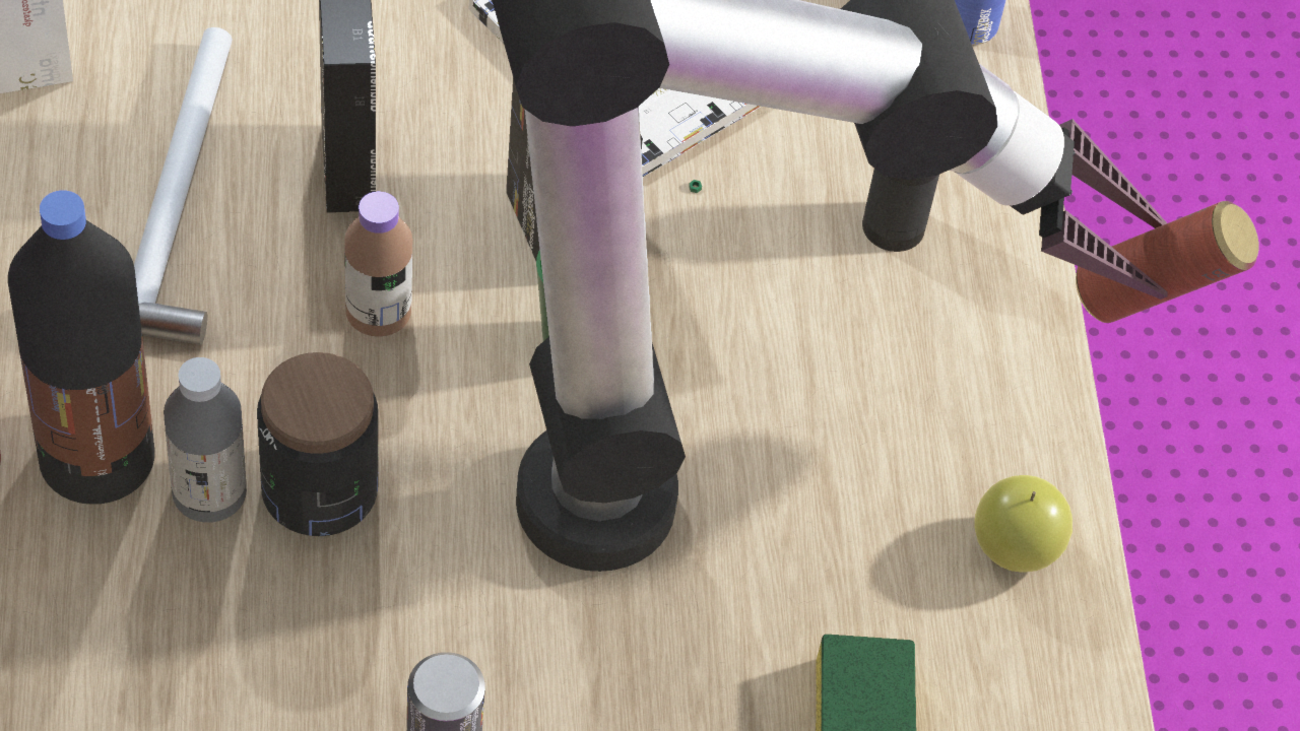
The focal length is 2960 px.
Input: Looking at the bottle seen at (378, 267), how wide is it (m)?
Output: Roughly 0.05 m.
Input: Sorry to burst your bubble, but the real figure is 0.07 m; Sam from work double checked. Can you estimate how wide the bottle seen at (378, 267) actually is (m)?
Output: It's 0.07 m.
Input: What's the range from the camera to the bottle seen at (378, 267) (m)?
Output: That's 3.13 m.
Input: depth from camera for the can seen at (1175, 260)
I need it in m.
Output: That's 2.96 m.
